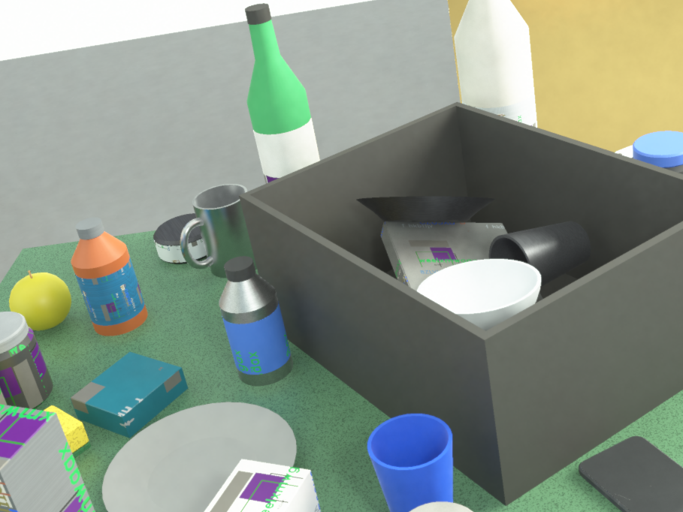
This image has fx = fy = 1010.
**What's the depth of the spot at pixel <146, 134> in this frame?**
423.4 centimetres

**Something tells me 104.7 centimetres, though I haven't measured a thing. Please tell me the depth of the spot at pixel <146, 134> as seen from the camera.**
423.4 centimetres

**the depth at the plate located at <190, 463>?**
96.5 centimetres

